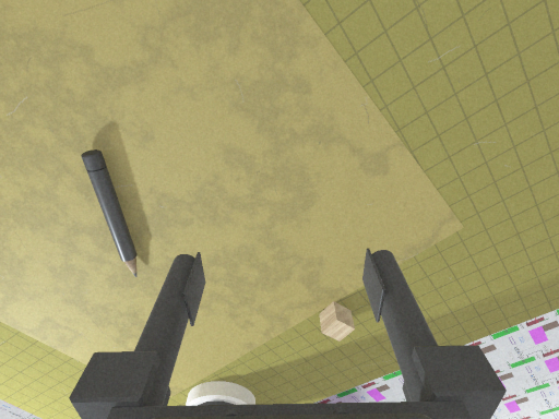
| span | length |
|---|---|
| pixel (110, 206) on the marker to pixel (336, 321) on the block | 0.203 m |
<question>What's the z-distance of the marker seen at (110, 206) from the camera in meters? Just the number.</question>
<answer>0.231</answer>
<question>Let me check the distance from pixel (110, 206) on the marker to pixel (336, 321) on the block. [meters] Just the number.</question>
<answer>0.203</answer>
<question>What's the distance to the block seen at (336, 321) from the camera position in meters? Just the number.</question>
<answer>0.279</answer>
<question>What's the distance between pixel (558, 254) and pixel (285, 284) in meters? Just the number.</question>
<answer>0.228</answer>
